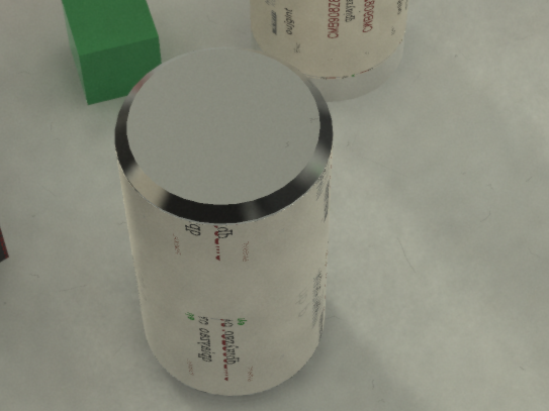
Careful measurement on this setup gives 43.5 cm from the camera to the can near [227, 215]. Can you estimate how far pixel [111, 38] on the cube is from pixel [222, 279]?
Around 15.7 cm.
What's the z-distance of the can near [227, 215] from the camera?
43.5 cm.
